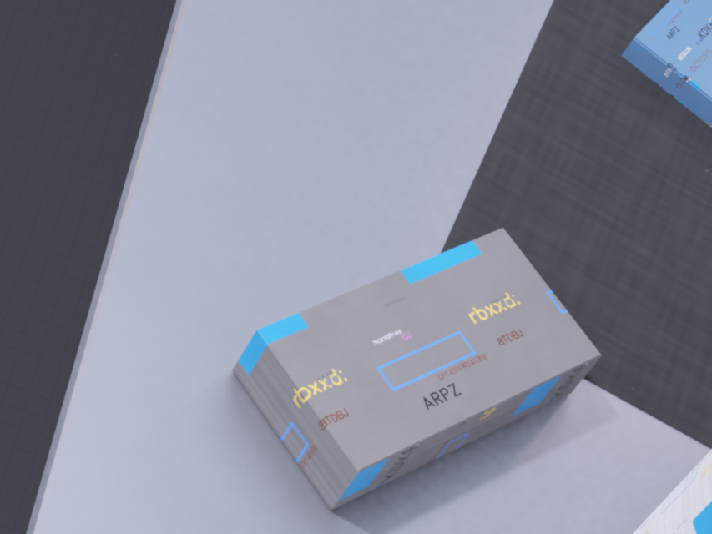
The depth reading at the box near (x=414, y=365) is 1126 mm.
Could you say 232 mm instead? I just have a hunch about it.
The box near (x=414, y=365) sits 1126 mm from the camera.
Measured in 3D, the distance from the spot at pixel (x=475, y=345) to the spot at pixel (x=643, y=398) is 123 mm.
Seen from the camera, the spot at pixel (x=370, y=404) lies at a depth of 1101 mm.
